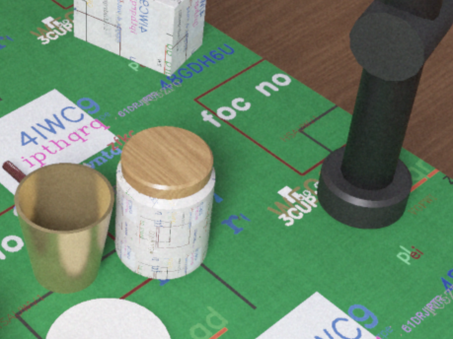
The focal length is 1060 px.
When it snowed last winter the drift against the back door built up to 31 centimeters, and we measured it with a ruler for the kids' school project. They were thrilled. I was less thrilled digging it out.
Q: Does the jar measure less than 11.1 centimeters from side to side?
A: Yes.
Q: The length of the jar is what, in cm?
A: 12.4
